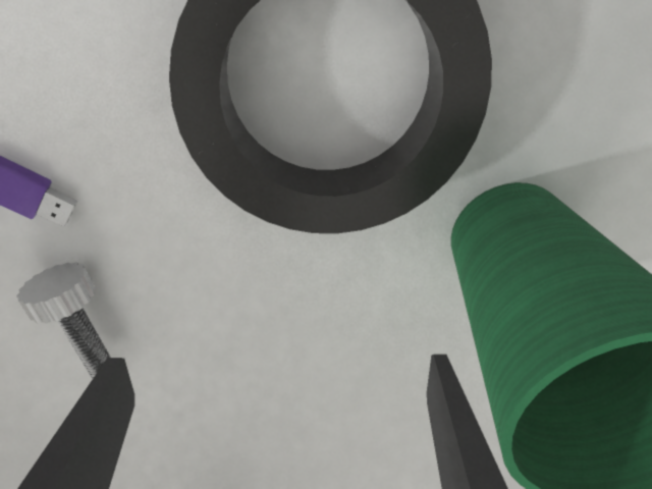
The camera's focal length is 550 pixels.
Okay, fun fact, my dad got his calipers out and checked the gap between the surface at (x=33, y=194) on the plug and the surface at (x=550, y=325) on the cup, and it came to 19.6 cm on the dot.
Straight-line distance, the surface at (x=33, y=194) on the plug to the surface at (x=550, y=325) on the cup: 19.6 cm.
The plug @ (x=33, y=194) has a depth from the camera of 22 cm.
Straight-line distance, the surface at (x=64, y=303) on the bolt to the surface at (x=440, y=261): 16.4 cm.
